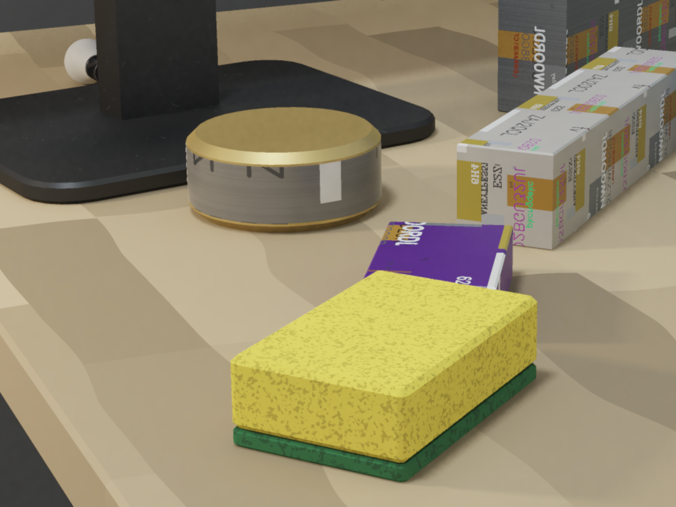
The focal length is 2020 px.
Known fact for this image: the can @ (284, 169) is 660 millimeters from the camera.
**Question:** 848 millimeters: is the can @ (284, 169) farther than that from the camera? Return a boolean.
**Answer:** false

